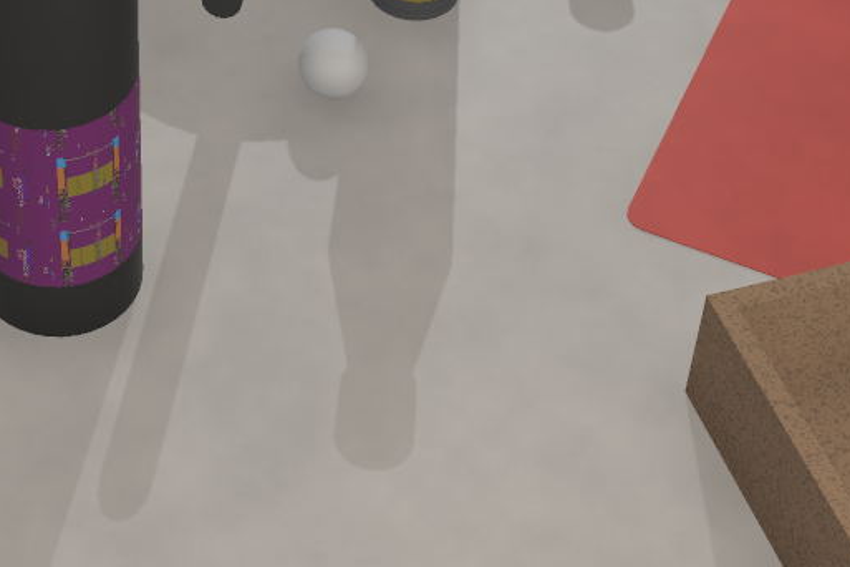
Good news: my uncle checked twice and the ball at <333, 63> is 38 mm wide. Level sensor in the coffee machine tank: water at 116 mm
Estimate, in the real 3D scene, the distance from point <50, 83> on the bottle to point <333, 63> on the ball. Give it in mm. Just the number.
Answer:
270
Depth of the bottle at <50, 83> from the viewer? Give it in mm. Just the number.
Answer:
1139
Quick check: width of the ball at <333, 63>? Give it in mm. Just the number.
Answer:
38
